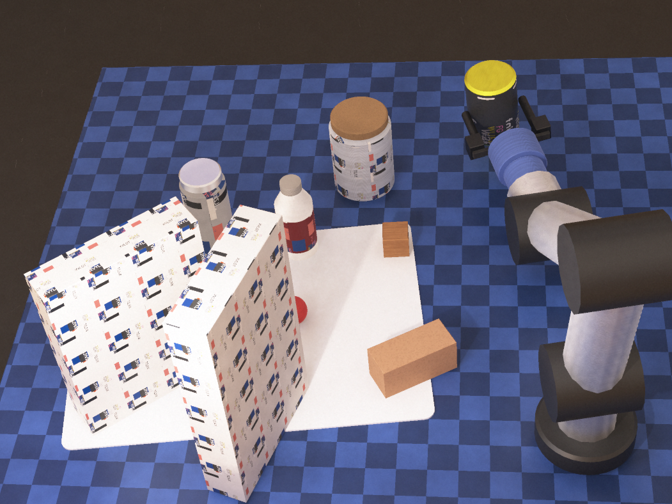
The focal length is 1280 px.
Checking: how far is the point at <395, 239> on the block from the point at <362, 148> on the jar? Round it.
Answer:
14 centimetres
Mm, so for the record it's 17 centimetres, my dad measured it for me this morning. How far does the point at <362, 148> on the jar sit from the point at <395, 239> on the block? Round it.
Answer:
17 centimetres
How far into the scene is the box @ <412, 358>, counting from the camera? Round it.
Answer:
196 centimetres
